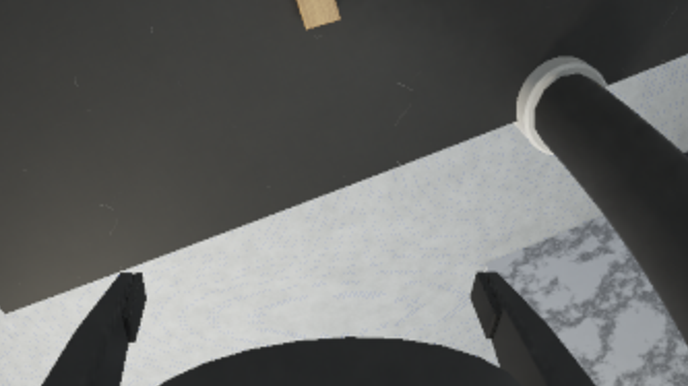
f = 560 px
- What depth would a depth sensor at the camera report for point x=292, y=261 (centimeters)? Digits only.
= 169.2
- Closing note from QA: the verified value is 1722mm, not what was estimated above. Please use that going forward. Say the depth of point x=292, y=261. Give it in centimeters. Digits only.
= 172.2
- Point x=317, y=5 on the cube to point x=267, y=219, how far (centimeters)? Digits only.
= 126.7
